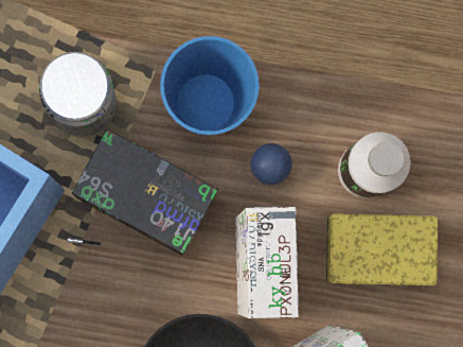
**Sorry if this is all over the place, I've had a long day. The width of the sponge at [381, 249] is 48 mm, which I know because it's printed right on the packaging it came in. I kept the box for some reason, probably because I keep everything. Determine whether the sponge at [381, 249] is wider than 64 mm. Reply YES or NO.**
NO

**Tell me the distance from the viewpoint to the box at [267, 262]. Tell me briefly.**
The z-distance from the camera to the box at [267, 262] is 785 mm.

